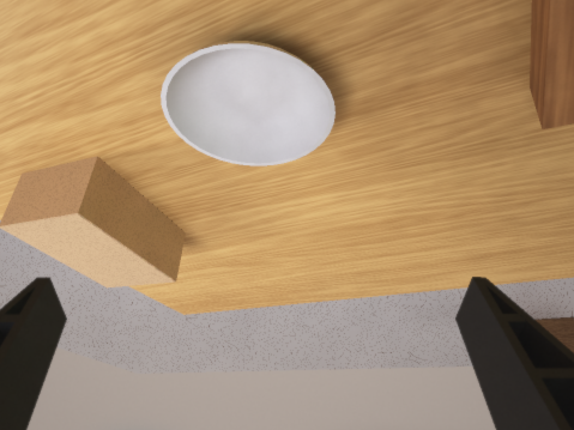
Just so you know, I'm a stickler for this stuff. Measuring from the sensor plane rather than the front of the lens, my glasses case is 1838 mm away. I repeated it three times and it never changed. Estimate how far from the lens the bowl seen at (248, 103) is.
~283 mm.

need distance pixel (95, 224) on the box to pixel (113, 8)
~164 mm.

